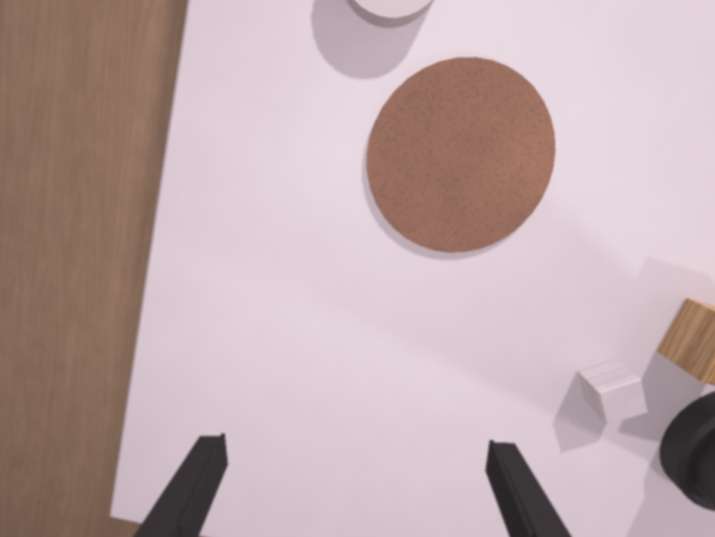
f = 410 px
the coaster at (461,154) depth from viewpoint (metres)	0.226
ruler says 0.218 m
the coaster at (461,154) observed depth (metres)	0.218
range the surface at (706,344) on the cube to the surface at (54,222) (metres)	1.177
